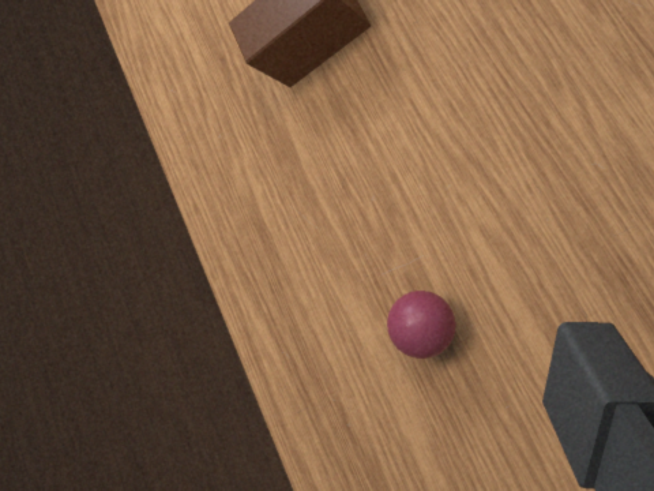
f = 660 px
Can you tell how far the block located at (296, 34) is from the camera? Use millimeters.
The block located at (296, 34) is at a depth of 416 mm.
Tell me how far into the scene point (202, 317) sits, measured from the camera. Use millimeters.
The distance between the lens and point (202, 317) is 1578 mm.
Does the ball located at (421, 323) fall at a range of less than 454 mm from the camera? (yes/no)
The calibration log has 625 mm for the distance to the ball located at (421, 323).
No
